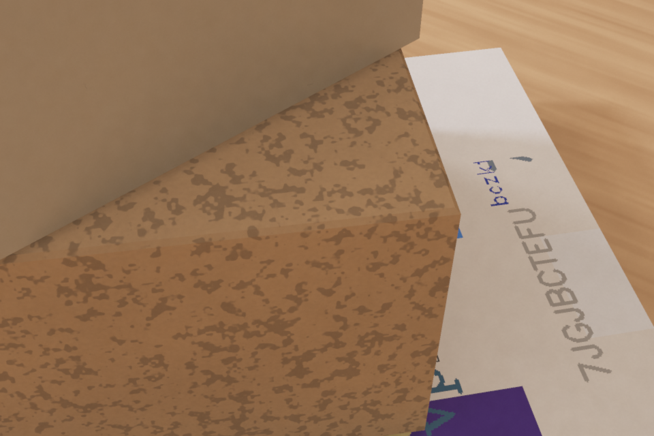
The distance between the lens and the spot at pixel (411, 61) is 0.26 meters.
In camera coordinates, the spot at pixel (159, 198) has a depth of 0.13 meters.
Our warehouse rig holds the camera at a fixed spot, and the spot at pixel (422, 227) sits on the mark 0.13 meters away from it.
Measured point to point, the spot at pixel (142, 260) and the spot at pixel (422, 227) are 0.04 meters apart.
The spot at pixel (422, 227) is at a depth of 0.13 meters.
